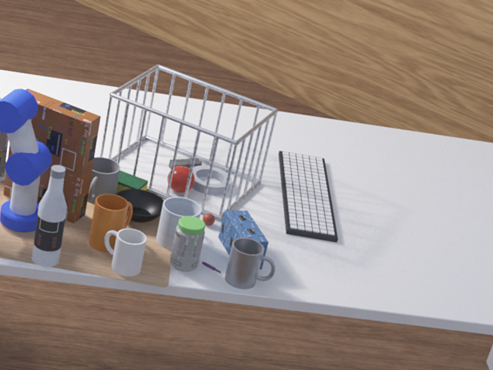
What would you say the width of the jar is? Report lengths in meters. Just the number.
0.06
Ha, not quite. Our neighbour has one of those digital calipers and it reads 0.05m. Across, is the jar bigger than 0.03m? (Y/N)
Y
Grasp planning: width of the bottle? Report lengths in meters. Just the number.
0.04
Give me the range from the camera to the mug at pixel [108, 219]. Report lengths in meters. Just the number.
2.07
